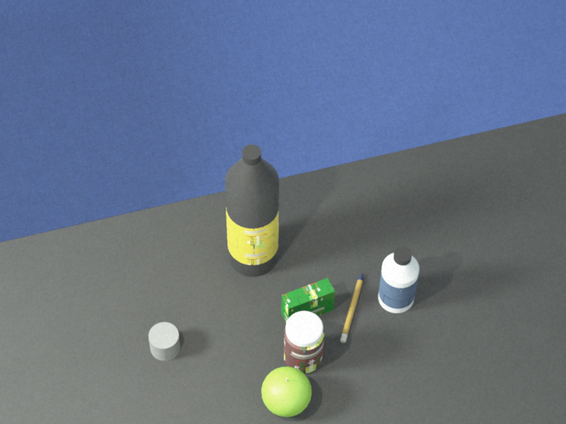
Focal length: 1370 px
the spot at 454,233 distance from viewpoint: 2.46 meters
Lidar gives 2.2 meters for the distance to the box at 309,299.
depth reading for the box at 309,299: 2.2 meters
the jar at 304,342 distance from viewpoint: 2.11 meters
